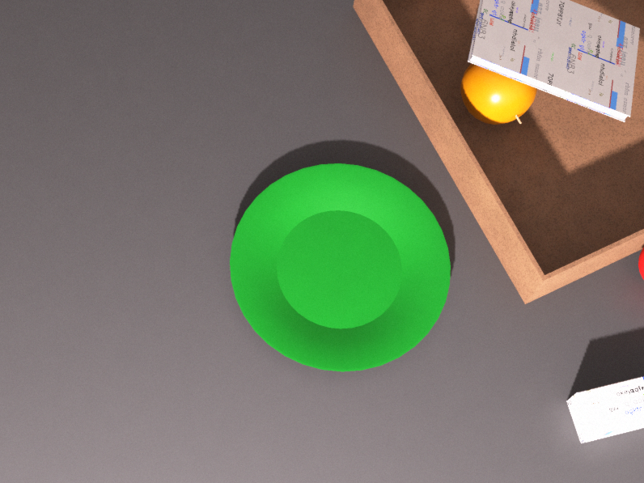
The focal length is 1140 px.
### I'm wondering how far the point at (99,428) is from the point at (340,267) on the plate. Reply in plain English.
The distance from the point at (340,267) on the plate to the point at (99,428) is 29.7 centimeters.

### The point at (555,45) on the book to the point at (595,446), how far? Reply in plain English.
Between the point at (555,45) on the book and the point at (595,446), the distance is 42.4 centimeters.

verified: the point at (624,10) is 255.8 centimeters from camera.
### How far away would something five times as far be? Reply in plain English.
That would be 1279 centimeters.

